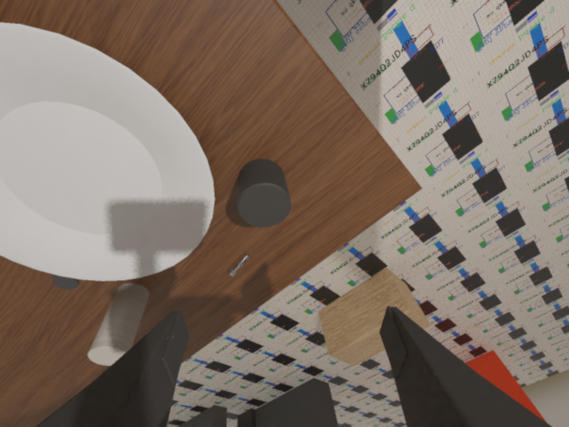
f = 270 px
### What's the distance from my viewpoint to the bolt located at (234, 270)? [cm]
27.6

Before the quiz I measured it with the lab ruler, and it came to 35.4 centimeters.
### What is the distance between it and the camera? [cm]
35.4

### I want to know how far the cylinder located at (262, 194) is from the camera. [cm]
23.9

